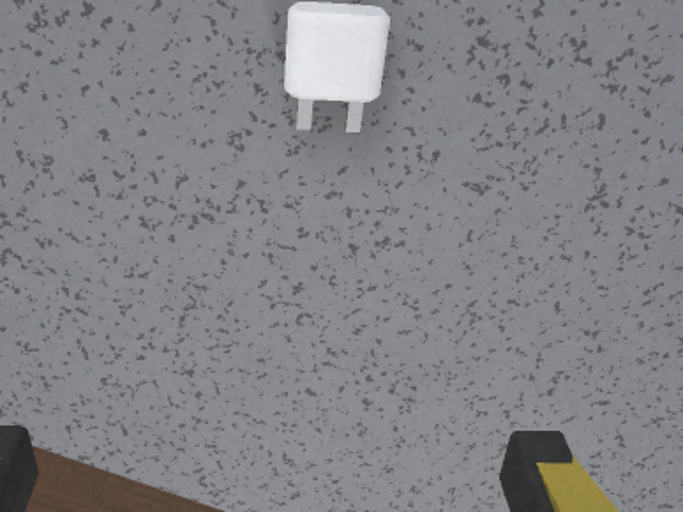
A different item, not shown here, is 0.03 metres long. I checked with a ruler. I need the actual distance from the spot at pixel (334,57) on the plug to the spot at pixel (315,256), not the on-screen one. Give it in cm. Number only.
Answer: 11.2
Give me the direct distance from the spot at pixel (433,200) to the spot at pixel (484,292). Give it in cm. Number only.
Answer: 6.6
